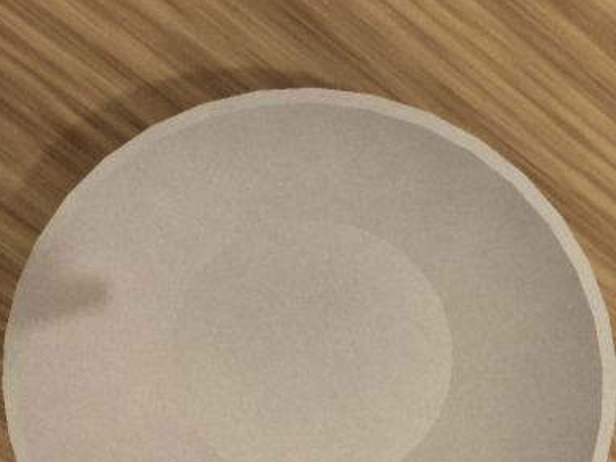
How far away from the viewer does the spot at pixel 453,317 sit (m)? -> 0.196
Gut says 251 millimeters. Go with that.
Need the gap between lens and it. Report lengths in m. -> 0.196
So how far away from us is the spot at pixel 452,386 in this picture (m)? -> 0.2
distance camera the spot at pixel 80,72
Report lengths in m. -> 0.197
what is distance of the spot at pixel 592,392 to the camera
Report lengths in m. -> 0.169
